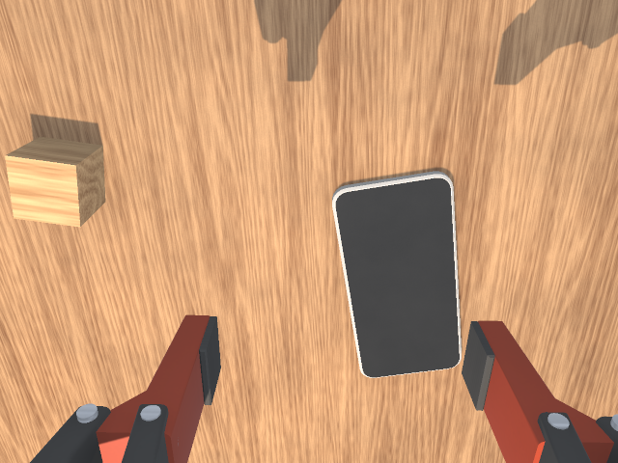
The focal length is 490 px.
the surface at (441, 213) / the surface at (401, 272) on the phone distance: 49 mm
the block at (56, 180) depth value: 273 mm
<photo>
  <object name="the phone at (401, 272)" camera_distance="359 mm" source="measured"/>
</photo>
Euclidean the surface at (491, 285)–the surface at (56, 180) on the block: 311 mm
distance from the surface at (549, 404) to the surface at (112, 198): 303 mm
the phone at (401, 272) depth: 359 mm
